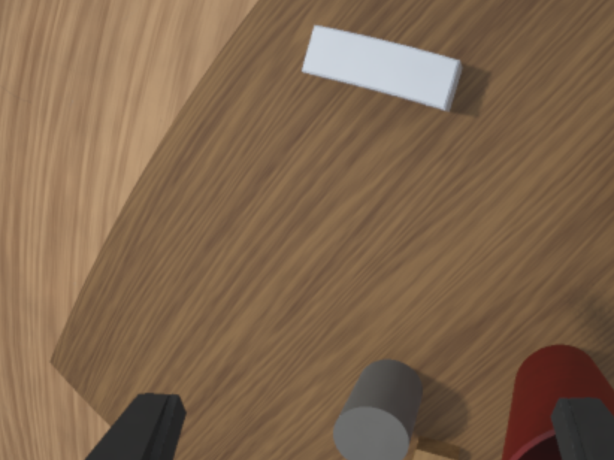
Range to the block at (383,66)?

9.8 inches.

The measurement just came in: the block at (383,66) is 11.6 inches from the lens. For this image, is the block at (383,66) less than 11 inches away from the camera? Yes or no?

No.

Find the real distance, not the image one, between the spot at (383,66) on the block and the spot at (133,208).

9.7 inches.

